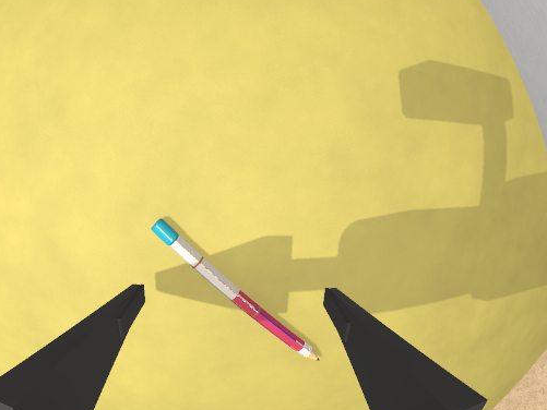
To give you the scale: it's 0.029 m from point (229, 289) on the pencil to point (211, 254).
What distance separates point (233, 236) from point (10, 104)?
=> 0.212 m
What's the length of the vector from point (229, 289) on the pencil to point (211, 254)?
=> 0.029 m
